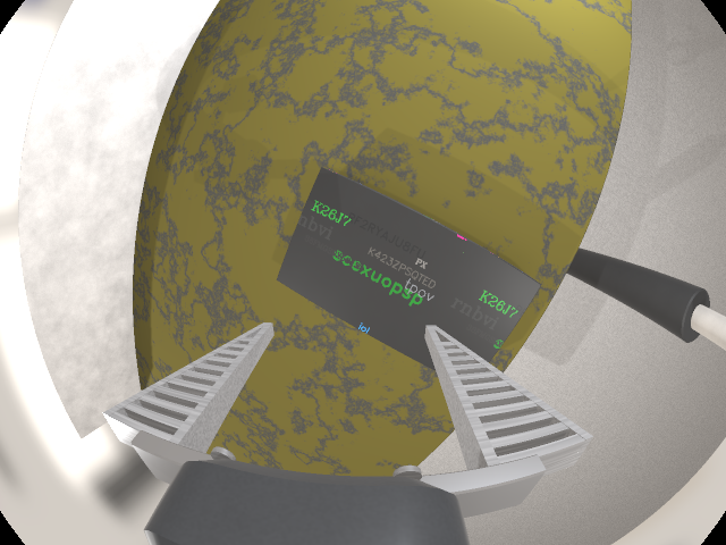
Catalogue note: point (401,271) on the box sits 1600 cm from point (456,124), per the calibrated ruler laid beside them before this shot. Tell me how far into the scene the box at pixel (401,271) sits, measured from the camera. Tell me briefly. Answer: 26.2 cm.
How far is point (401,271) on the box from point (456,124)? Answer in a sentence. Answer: I think there's been a mix-up: it looks like 18 cm, not 1600 cm.
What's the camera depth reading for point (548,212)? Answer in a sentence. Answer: Point (548,212) sits about 25.2 cm away.
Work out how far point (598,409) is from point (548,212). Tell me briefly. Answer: Around 161.9 cm, point to point.
